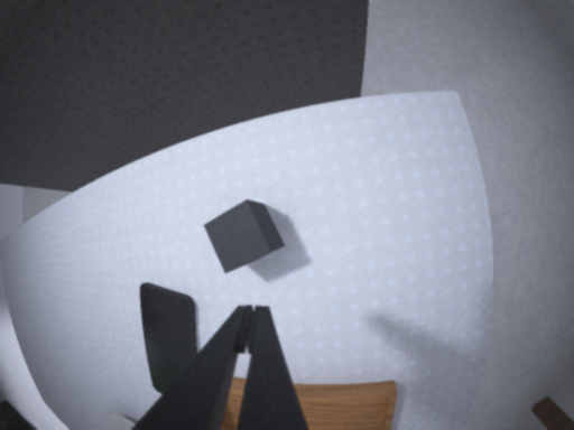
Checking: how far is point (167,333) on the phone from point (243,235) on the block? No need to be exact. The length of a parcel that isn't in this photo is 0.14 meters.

About 0.15 meters

